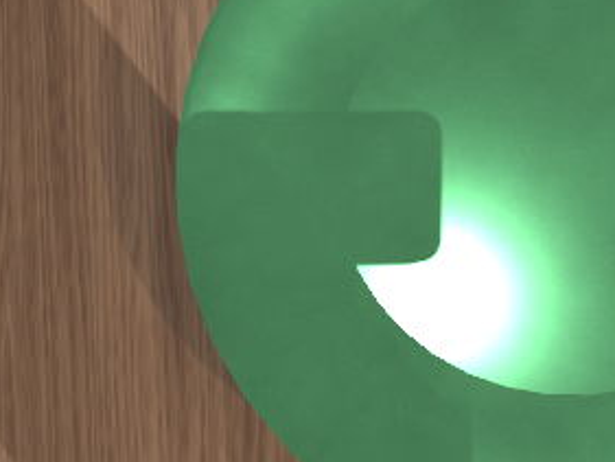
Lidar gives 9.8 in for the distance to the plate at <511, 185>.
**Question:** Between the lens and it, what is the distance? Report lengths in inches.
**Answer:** 9.8

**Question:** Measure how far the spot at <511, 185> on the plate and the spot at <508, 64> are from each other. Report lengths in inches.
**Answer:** 1.6

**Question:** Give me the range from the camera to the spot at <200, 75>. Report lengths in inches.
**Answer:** 9.6

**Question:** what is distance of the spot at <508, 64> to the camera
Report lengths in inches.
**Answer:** 9.9

